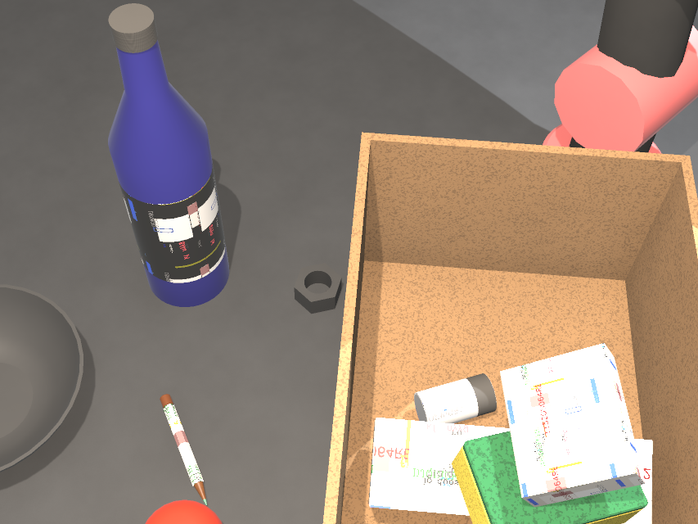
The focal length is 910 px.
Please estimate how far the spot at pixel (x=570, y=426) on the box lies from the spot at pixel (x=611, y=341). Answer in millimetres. 240 millimetres
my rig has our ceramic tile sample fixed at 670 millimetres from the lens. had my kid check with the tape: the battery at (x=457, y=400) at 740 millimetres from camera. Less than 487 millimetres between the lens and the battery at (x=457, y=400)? nope
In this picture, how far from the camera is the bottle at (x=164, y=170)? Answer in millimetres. 676 millimetres
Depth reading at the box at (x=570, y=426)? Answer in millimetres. 593 millimetres
